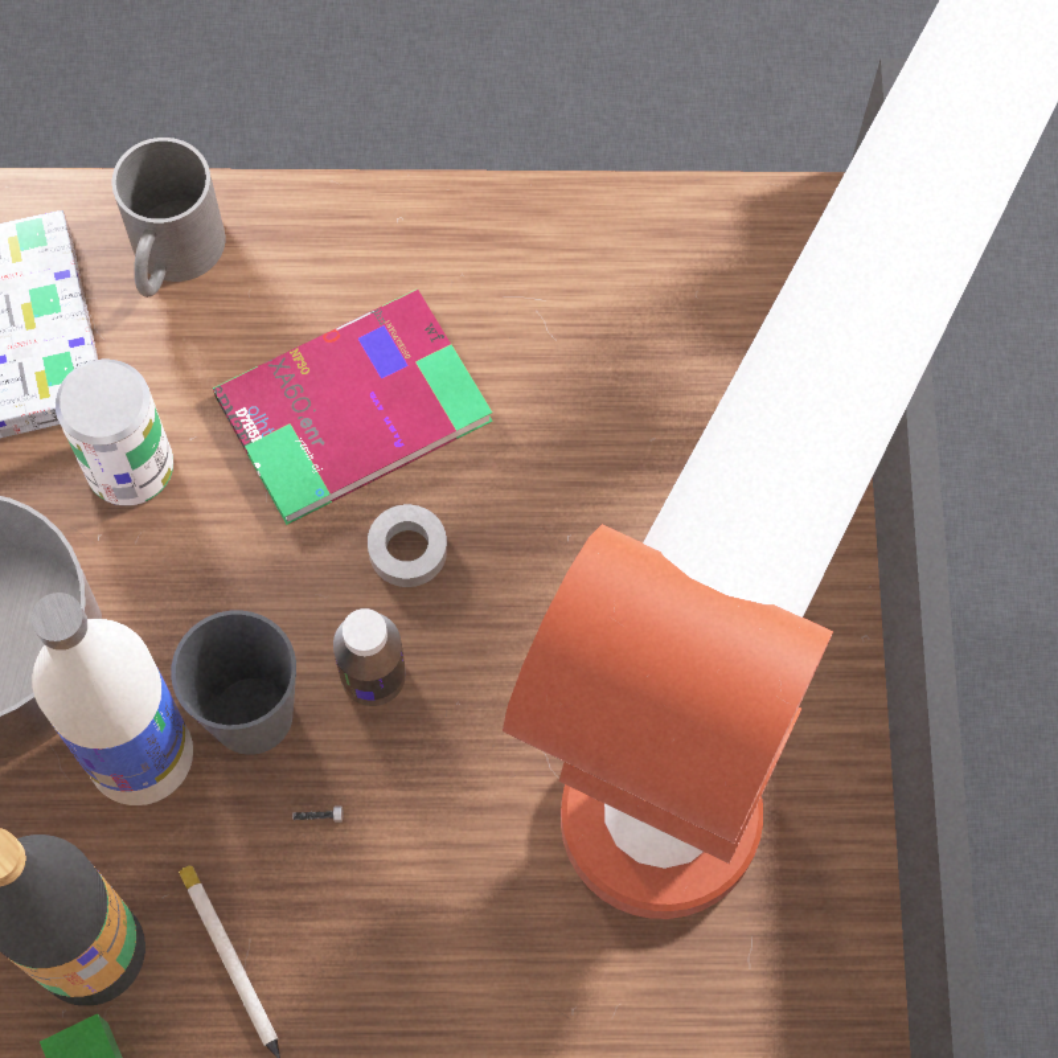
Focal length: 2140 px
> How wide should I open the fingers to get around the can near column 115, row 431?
0.06 metres
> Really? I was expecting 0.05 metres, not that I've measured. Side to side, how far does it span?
0.06 metres
